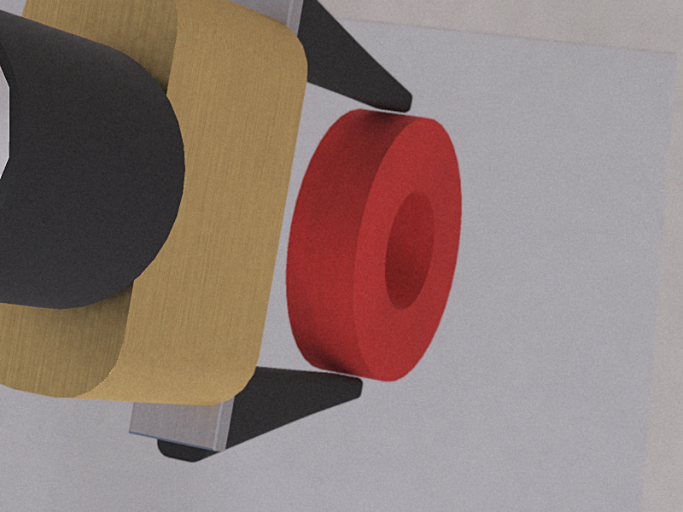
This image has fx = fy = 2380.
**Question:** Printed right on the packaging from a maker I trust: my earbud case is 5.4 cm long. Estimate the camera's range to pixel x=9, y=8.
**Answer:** 99.2 cm.

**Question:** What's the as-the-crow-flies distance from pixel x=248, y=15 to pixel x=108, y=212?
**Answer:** 8.4 cm.

